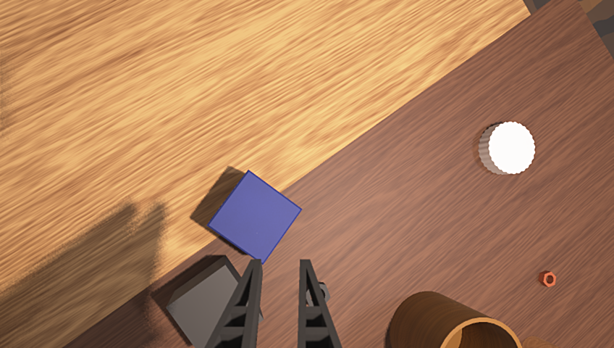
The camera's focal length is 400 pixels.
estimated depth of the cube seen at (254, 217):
286 mm
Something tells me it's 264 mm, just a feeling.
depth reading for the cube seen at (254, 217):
286 mm
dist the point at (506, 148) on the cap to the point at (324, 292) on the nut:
210 mm
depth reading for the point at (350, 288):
347 mm
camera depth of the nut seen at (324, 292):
332 mm
